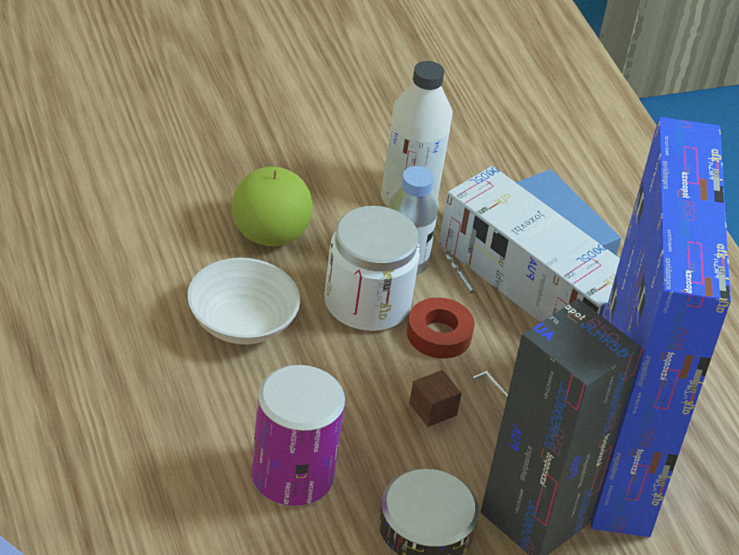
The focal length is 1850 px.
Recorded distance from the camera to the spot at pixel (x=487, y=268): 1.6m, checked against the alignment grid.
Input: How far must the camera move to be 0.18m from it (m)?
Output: 1.42
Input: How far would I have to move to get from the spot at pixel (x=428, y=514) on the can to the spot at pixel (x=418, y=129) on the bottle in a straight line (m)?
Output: 0.37
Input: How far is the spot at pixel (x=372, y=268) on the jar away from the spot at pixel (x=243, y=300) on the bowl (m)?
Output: 0.13
